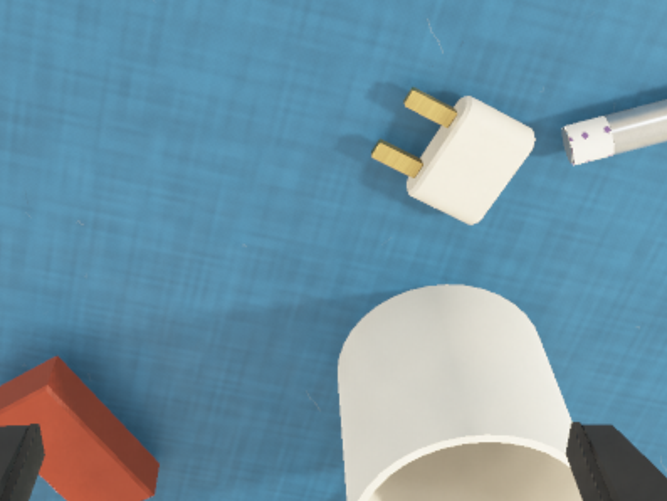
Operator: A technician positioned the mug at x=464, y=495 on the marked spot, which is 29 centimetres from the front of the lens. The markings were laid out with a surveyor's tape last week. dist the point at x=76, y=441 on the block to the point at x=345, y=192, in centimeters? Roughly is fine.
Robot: 11 centimetres
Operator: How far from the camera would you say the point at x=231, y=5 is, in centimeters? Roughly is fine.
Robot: 23 centimetres
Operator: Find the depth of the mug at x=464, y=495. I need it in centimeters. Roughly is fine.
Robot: 29 centimetres
